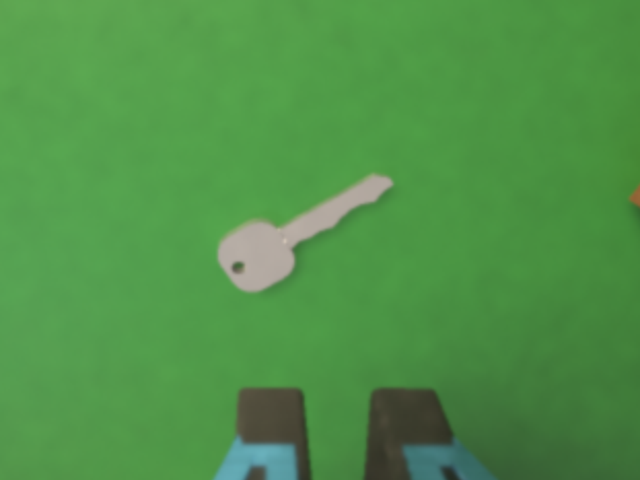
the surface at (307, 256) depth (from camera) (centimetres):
17.8
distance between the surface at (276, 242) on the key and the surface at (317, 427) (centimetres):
6.9
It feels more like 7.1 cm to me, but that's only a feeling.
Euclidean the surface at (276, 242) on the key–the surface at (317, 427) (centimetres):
6.9
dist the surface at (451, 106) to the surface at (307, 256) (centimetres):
5.5
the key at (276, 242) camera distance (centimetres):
17.2
